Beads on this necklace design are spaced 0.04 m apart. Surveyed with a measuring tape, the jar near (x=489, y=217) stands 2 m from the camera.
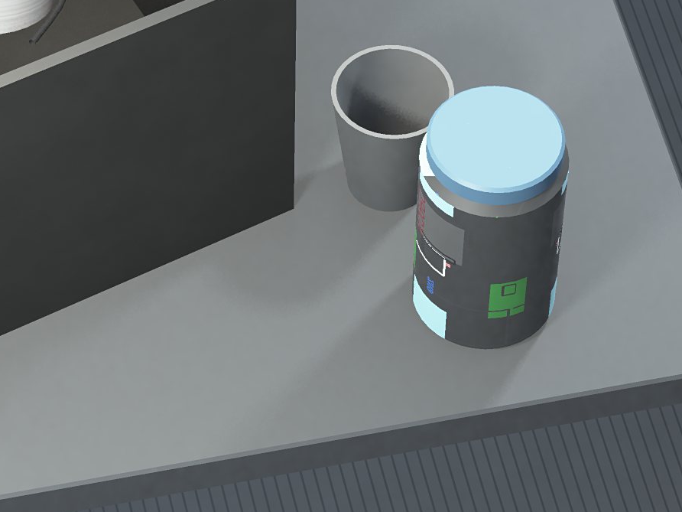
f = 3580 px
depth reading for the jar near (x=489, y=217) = 2 m
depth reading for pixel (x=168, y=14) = 2 m
